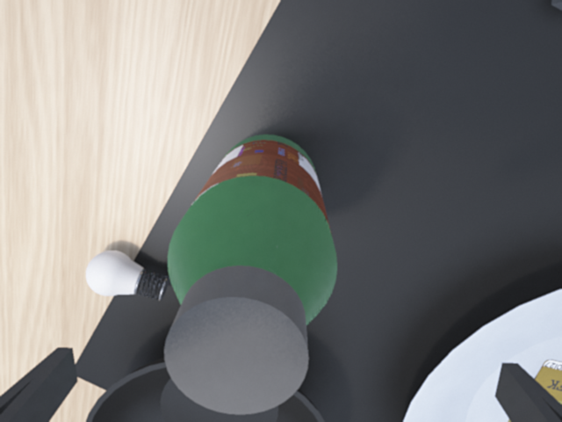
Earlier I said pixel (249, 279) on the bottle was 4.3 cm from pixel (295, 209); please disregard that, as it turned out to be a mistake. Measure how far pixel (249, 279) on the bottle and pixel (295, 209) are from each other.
3.1 cm
